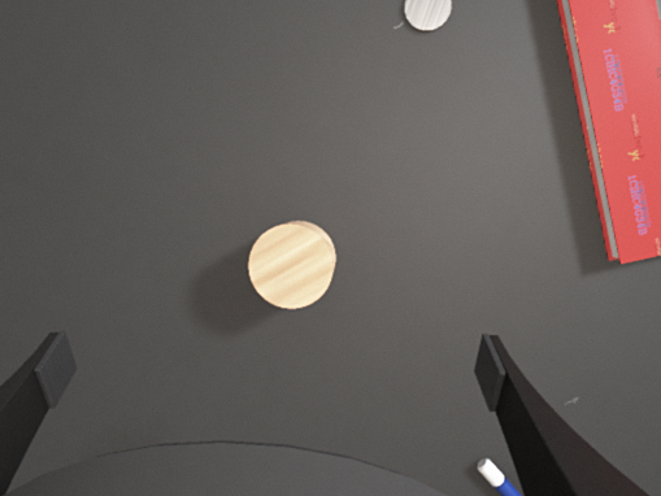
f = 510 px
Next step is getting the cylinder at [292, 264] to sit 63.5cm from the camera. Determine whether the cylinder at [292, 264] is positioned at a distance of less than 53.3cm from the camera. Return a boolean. True
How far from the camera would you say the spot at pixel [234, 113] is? 24.4cm.
